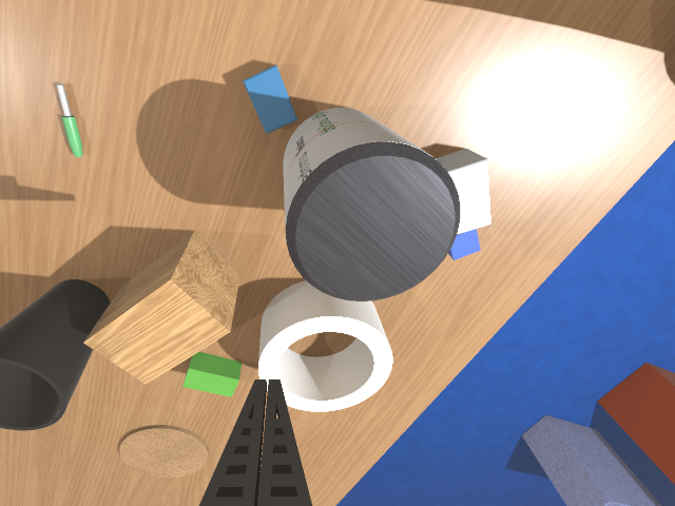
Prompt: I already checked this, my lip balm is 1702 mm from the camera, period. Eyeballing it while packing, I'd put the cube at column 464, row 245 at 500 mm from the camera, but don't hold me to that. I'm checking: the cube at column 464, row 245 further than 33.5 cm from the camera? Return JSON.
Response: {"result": false}

